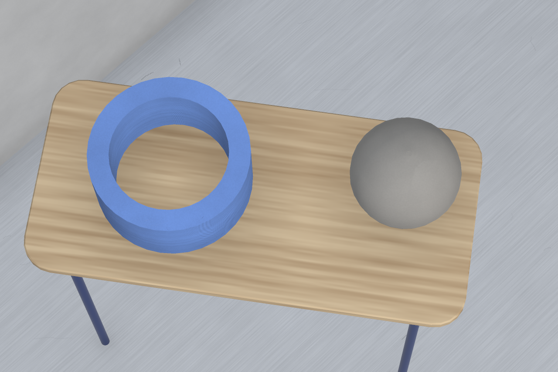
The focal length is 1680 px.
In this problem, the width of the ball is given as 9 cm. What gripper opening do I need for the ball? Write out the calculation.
Actual size = 9.0 cm (from the question)
There's nothing to calculate: the width is 9.0 cm.
